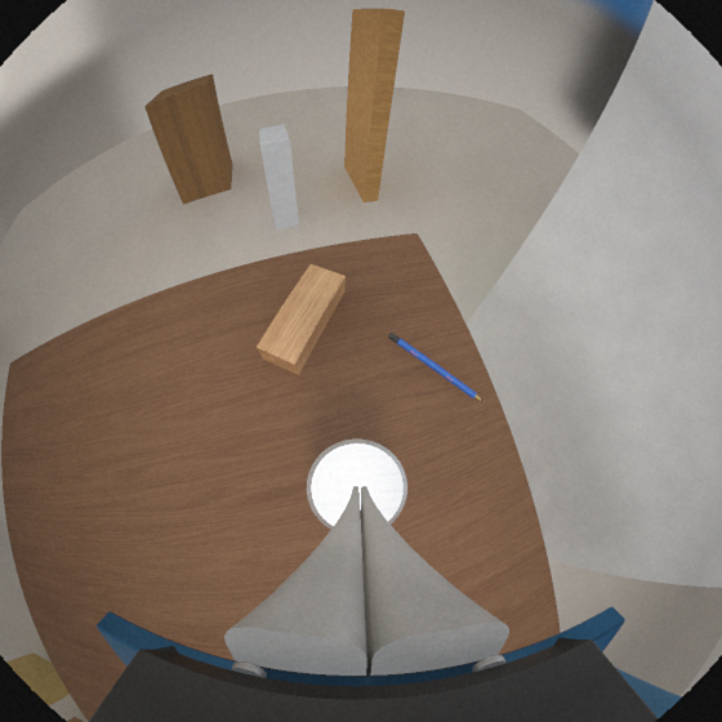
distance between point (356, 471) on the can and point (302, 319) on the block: 192 millimetres.
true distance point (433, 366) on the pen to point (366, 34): 1571 millimetres.
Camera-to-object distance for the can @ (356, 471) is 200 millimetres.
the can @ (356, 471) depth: 200 millimetres.
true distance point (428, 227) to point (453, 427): 1532 millimetres.
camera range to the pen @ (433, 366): 350 millimetres.
